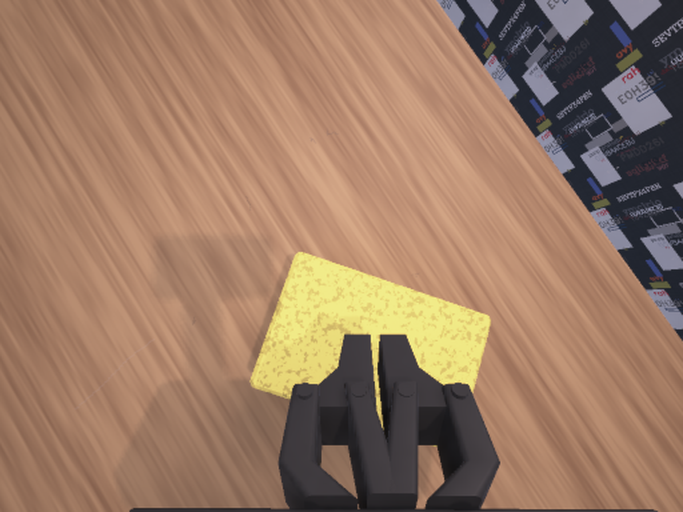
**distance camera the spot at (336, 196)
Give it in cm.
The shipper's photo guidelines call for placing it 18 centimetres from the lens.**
22 centimetres

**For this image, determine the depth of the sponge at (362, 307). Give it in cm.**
18 centimetres

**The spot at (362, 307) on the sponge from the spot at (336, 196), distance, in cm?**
8 centimetres

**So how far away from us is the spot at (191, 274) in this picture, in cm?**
21 centimetres

